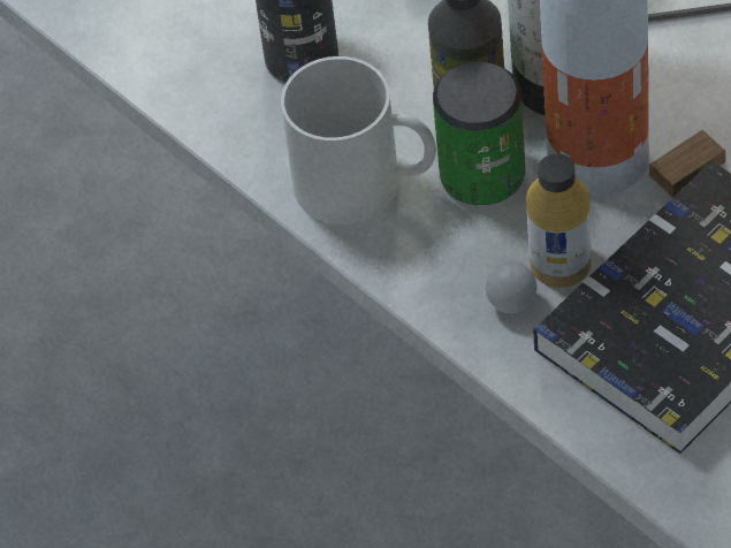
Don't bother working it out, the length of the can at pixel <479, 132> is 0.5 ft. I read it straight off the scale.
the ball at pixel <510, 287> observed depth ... 10.3 ft
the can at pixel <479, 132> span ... 0.5 ft
